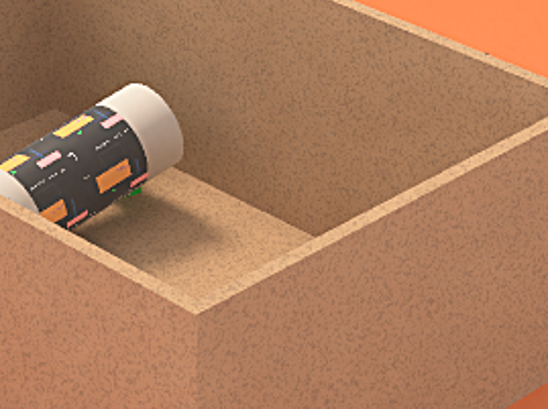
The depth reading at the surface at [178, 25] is 1.94 m.
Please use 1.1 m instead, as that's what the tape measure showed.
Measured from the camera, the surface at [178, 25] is 1.1 m away.
